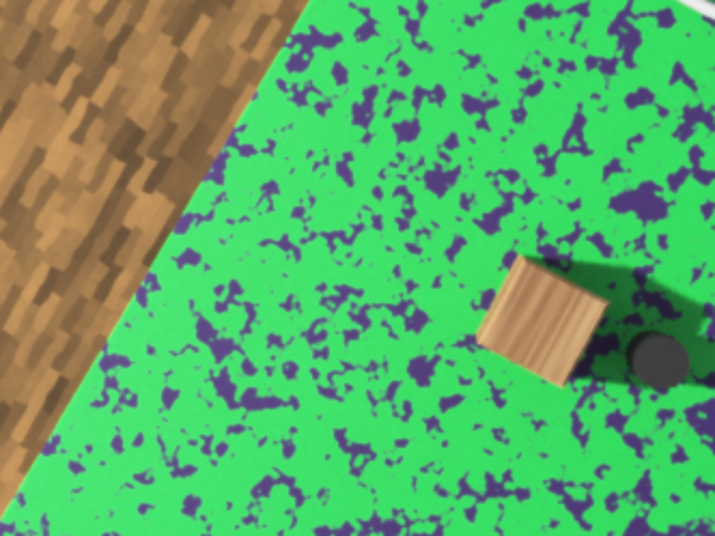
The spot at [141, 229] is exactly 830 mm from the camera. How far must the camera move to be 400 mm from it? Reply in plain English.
It works out to 430 mm.
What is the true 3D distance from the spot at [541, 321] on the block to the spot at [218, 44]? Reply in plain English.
The segment joining the spot at [541, 321] on the block and the spot at [218, 44] has a length of 594 mm.
